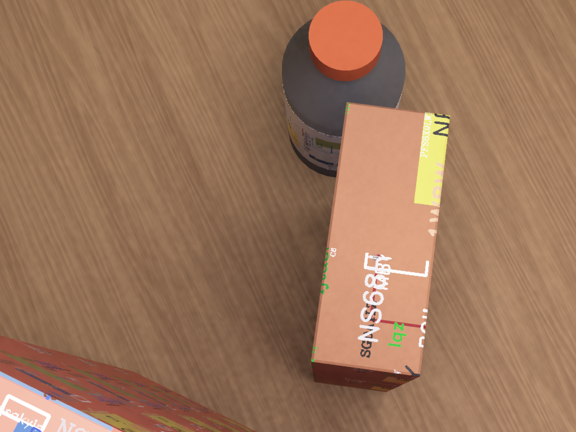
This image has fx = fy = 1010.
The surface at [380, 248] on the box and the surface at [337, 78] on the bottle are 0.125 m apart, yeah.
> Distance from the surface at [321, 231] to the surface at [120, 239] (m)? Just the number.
0.131
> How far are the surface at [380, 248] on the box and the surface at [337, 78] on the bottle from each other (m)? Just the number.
0.125
